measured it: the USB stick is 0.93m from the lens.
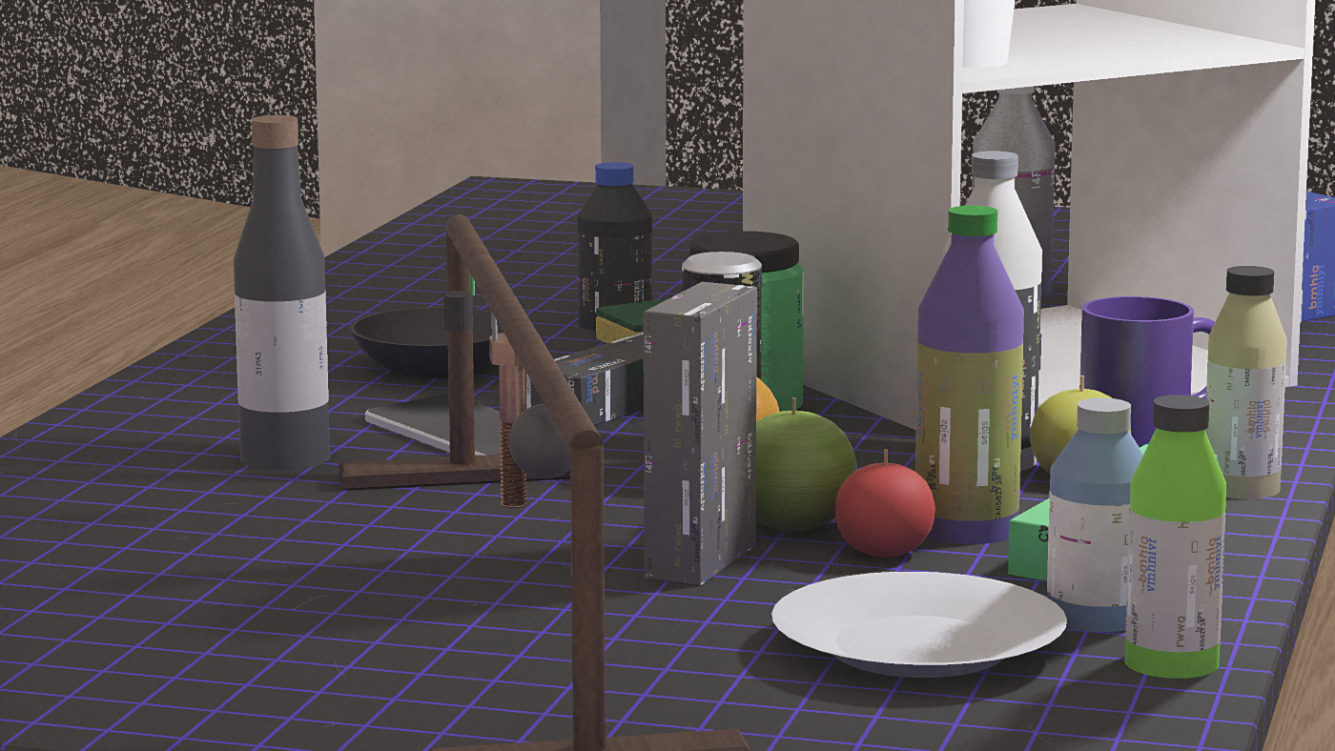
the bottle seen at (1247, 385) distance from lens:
2.12m
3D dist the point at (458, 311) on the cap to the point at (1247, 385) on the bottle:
0.5m
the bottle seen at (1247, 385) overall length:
0.15m
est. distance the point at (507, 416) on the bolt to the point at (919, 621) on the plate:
0.29m
